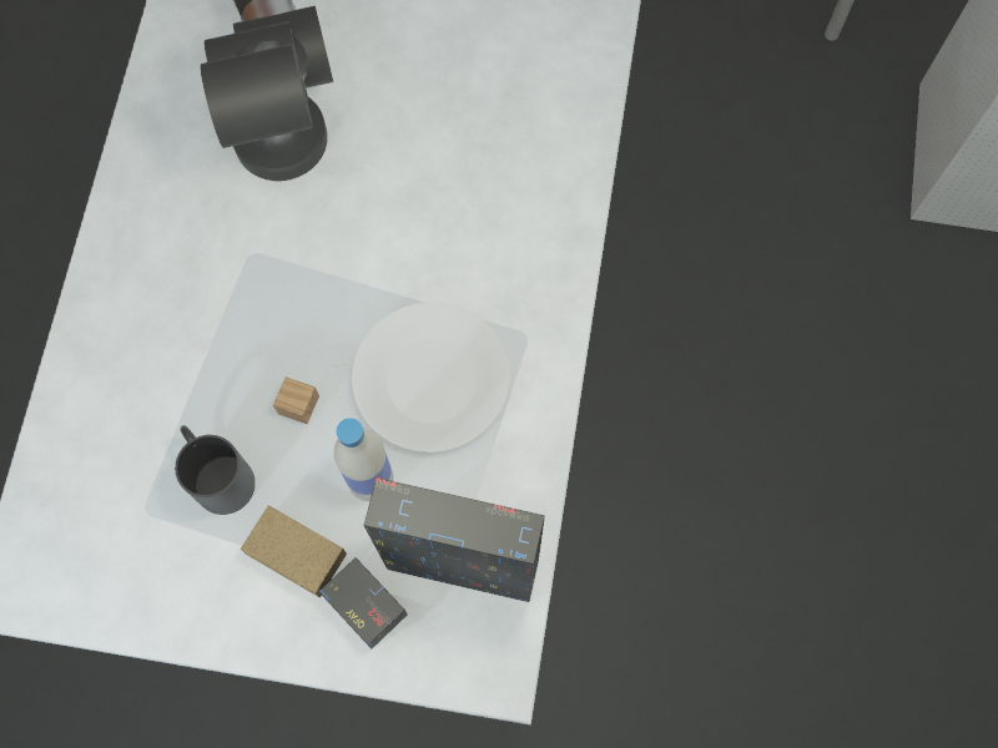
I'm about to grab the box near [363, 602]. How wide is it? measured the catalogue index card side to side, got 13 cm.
approximately 6 cm

